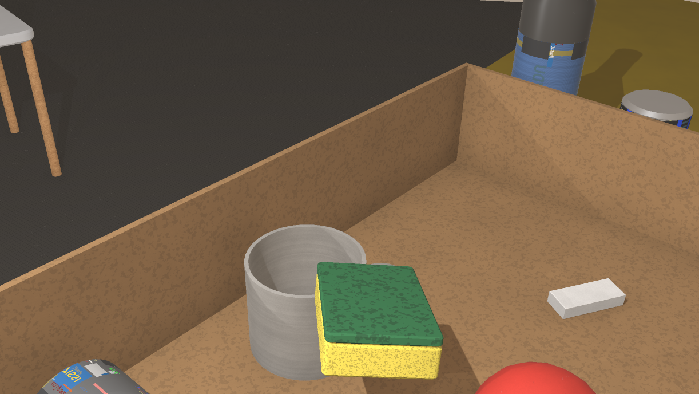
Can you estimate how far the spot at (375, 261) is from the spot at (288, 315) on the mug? 17.5 cm
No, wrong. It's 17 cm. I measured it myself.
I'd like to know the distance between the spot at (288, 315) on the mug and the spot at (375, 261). 17 cm
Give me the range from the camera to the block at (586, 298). 57.2 cm
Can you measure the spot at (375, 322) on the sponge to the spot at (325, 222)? 26.2 cm
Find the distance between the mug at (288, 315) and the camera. 47.3 cm
